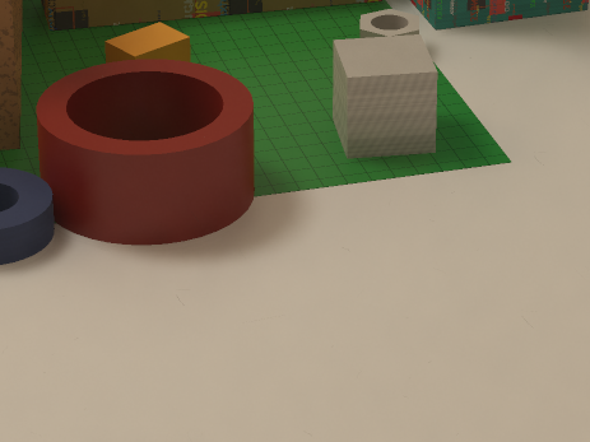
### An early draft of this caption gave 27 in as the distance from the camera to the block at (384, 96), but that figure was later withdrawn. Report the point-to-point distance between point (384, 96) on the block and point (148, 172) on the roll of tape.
5.7 in

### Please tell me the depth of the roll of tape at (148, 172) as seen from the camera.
45.6 in

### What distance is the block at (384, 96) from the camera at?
48.7 in

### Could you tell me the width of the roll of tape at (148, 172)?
4 in

